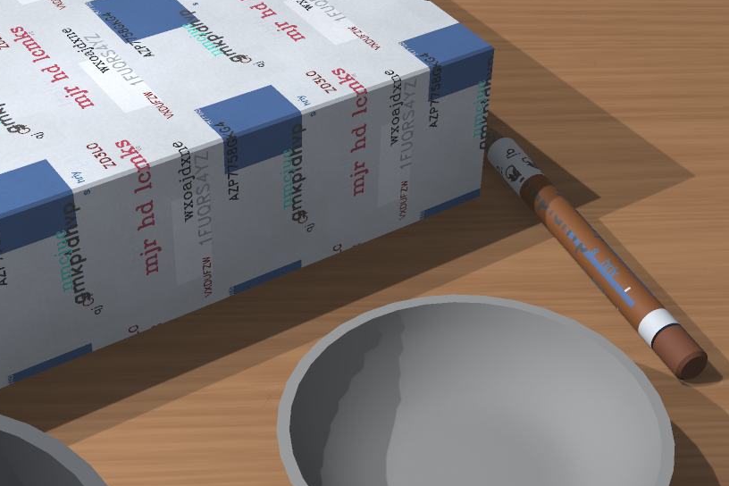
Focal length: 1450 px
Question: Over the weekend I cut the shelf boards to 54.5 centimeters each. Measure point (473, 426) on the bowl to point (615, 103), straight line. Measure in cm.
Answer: 16.7 centimeters.

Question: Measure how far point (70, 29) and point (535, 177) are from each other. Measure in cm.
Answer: 14.4 centimeters.

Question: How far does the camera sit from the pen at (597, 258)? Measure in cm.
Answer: 41.3 centimeters.

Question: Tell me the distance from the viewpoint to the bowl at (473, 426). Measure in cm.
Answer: 36.7 centimeters.

